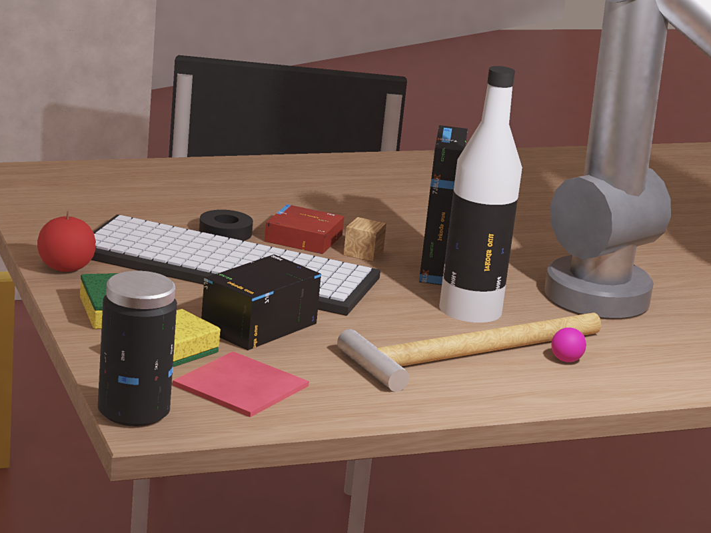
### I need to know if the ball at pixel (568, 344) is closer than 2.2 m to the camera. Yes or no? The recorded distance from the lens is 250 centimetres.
no

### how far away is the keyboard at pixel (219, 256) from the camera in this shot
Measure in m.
2.71 m

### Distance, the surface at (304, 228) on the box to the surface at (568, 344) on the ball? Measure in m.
0.5 m

